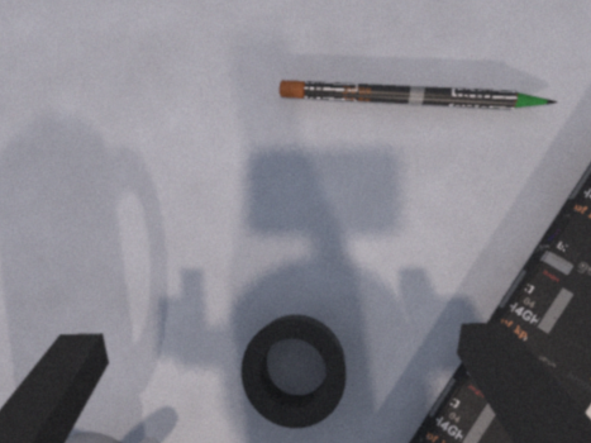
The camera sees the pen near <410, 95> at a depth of 8.3 inches.
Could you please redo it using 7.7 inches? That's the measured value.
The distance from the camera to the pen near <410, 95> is 7.7 inches.
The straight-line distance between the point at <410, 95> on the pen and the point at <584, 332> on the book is 4.9 inches.
